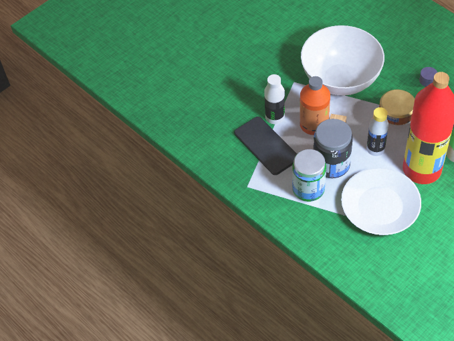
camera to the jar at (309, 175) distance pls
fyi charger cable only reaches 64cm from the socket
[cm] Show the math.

Physical span ≈ 6.9 cm
Endpoints: (292, 175), (325, 175)
Span in the image = 325 - 292 = 33 px
Focal length ≈ 890 px
Depth = focal length · physical span / span in the image = 890 · 6.9 / 33 = 186.1 cm
